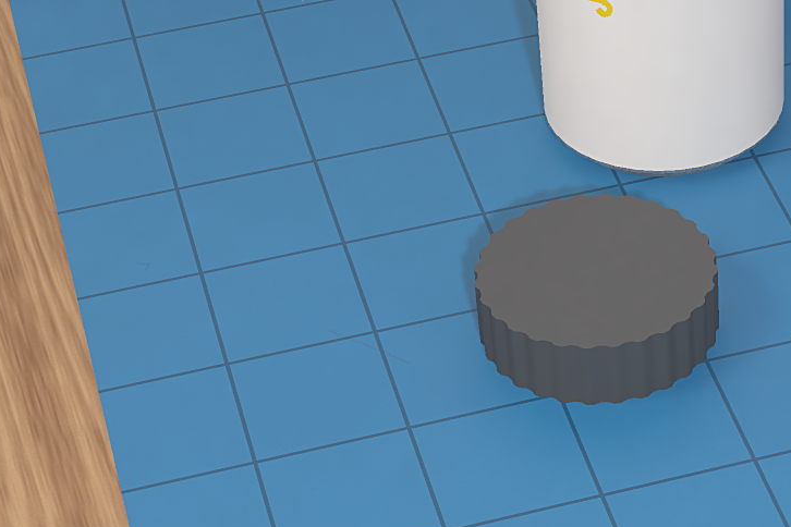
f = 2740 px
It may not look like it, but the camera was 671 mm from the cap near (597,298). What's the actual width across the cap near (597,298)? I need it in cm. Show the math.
Depth = 67.1 cm (as stated)
Edges: (476, 305), (717, 293)
Span in the image = √((717 - 476)² + (305 - 293)²) = 241 px
Real span = depth × span in the image / focal length = 67.1 × 241 / 2740 = 5.9 cm
